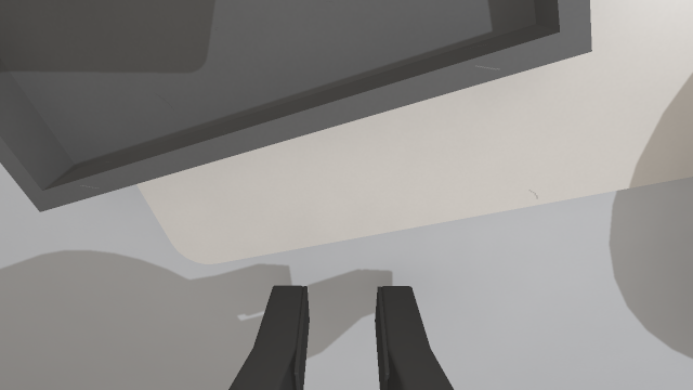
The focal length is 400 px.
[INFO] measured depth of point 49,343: 15.8 cm
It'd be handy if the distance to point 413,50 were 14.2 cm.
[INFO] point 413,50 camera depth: 8.7 cm
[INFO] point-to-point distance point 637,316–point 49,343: 21.4 cm
